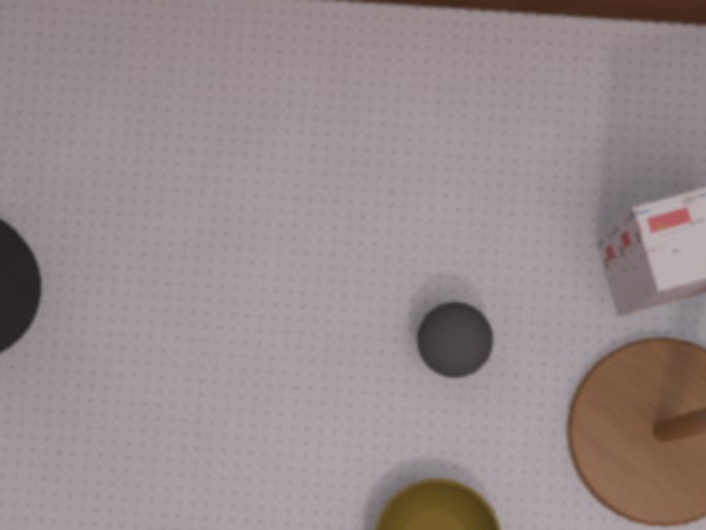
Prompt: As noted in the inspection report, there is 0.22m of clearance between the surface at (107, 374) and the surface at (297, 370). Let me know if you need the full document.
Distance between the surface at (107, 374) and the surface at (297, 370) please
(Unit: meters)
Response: I get 0.22m.

